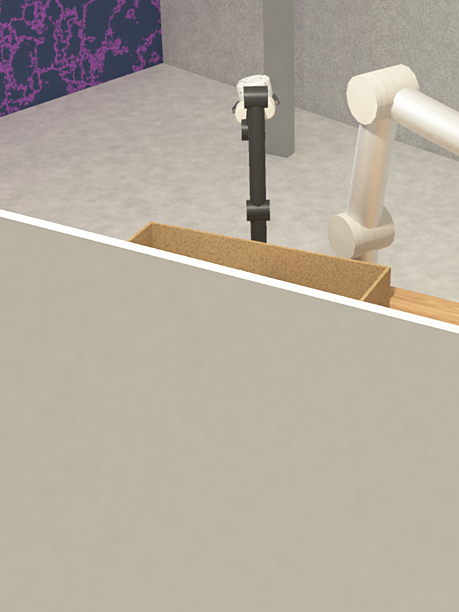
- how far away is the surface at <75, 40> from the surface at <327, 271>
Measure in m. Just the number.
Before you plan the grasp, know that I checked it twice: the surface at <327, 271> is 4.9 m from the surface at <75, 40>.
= 4.9
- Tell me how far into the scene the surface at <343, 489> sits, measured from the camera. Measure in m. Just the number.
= 2.66
